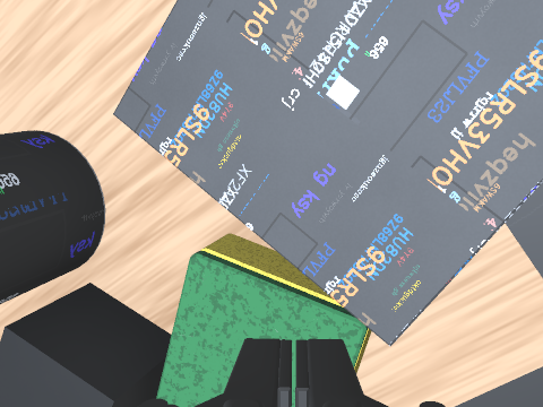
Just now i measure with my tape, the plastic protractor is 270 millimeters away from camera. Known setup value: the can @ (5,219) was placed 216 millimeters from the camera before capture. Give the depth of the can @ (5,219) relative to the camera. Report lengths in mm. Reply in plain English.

The answer is 216 millimeters.

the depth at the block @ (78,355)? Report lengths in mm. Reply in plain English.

Depth: 239 millimeters.

